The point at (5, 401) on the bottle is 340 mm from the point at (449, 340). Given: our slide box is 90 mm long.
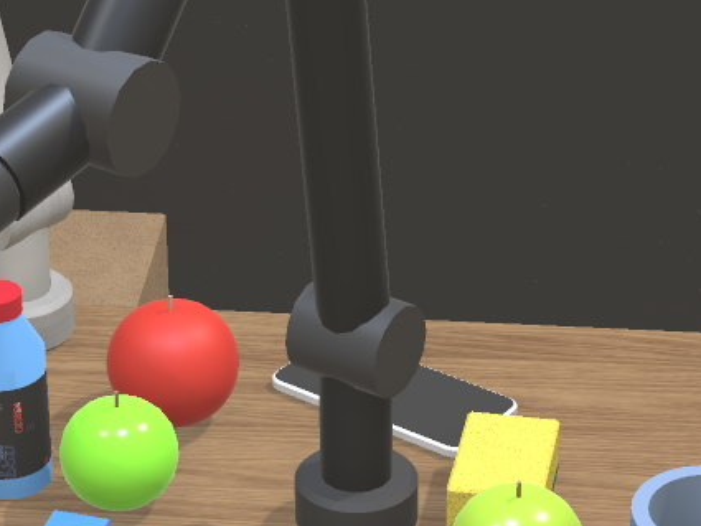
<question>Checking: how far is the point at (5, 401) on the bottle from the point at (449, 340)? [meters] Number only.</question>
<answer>0.34</answer>
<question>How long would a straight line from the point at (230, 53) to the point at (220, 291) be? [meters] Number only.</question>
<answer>0.75</answer>
